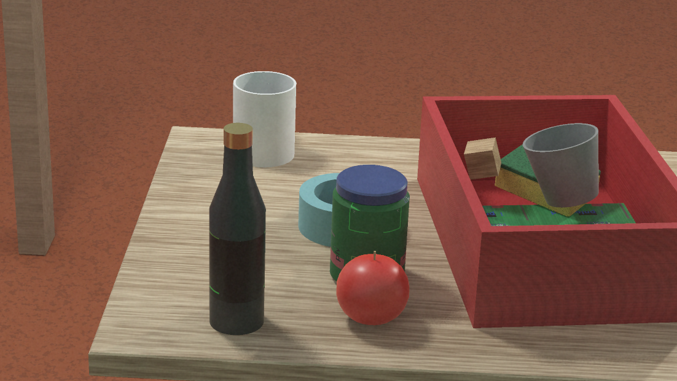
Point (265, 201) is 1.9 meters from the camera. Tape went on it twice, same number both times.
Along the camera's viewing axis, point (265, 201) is 1.9 meters out.
